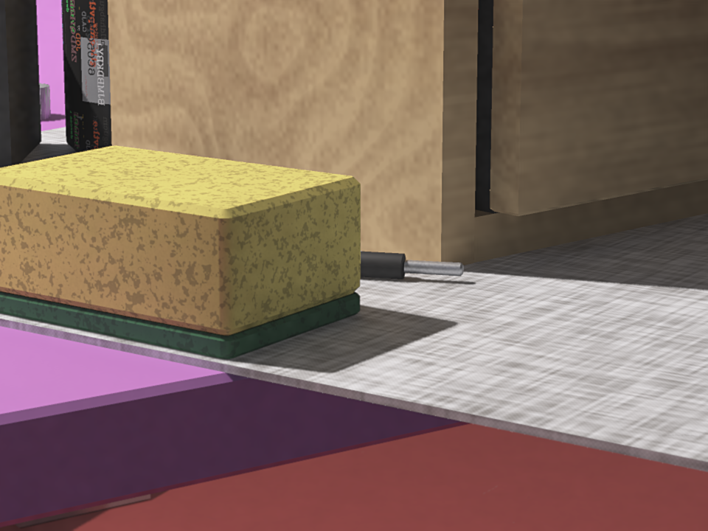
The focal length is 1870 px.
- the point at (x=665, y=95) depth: 60.9 centimetres
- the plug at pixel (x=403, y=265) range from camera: 55.5 centimetres
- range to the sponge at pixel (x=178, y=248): 47.3 centimetres
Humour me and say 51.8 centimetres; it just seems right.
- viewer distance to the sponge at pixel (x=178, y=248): 47.3 centimetres
